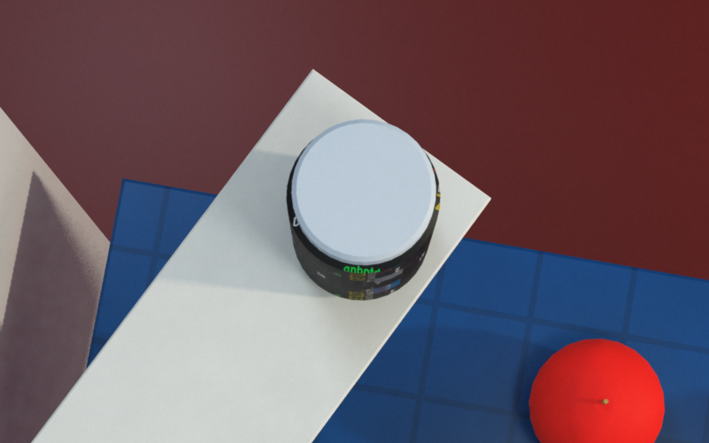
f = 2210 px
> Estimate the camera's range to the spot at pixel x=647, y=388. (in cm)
121.8 cm
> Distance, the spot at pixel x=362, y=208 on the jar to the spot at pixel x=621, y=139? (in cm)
110.1 cm
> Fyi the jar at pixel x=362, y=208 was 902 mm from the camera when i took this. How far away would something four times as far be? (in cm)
360.8 cm
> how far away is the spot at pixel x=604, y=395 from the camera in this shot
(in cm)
120.8 cm
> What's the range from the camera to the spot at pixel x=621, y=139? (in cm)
197.5 cm
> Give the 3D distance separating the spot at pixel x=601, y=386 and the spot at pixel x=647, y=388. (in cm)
2.7 cm
